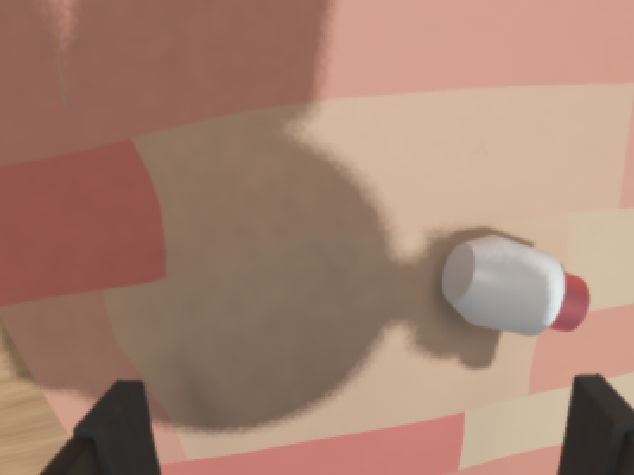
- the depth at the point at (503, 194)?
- roughly 4.8 in
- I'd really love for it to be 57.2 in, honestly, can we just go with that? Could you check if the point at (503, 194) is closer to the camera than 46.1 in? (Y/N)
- Y
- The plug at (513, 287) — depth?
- roughly 4.3 in
